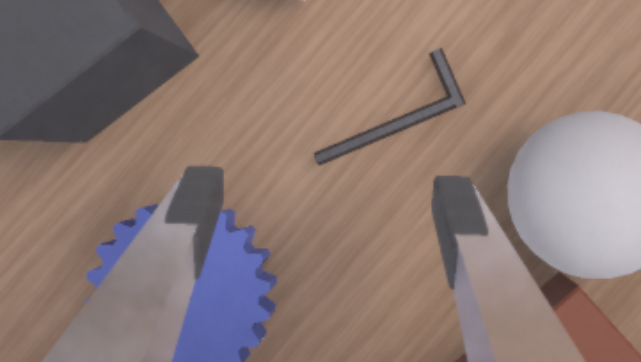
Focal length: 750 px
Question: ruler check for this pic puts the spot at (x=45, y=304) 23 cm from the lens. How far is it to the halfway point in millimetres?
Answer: 115 mm.

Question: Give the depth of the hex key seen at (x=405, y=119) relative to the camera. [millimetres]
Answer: 213 mm.

